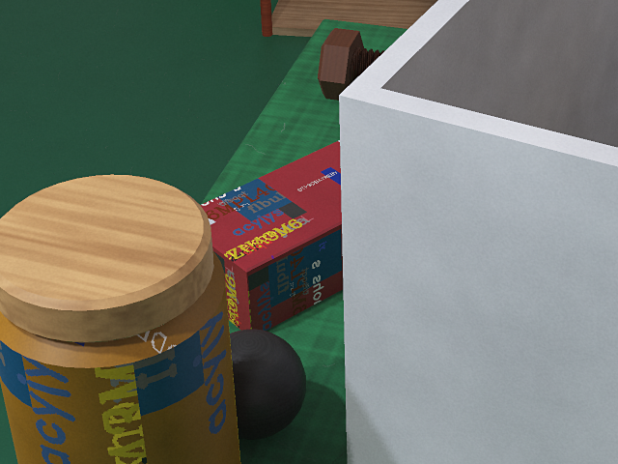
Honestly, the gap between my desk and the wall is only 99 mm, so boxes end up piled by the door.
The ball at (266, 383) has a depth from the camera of 482 mm.
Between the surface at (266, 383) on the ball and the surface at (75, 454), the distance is 98 mm.
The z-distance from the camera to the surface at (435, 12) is 408 mm.
